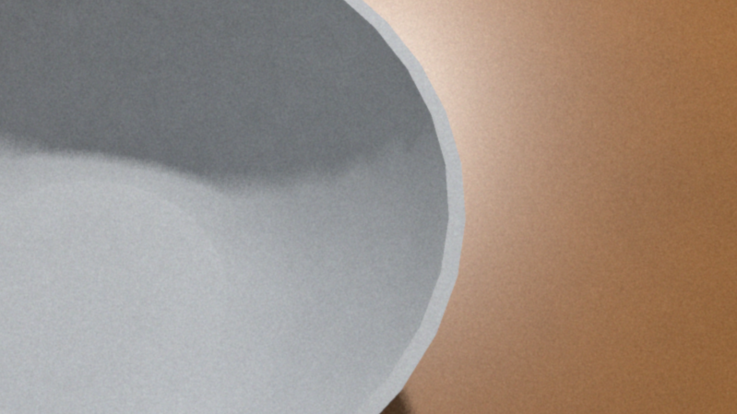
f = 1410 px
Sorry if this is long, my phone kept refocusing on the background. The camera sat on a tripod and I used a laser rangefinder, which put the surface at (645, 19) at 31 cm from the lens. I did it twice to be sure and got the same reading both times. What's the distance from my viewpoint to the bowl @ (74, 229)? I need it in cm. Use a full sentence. The camera is separated from the bowl @ (74, 229) by 26 centimeters.
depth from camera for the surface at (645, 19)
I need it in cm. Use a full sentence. The surface at (645, 19) is at a depth of 31 centimeters.
